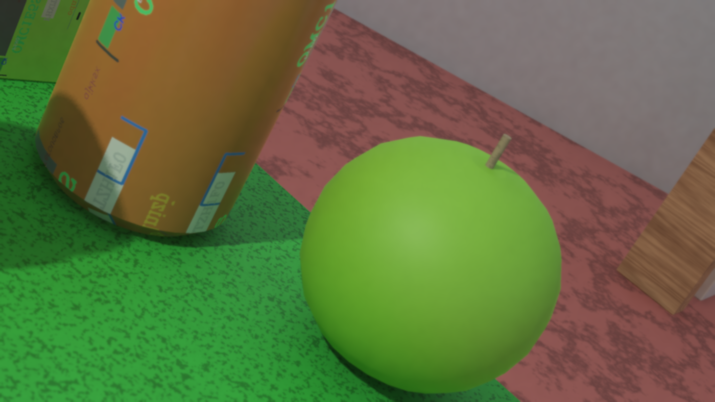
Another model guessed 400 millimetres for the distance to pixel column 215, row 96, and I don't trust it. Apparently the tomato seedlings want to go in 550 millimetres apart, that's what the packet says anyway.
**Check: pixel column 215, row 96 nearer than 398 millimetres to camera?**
Yes.

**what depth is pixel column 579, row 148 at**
3357 millimetres.

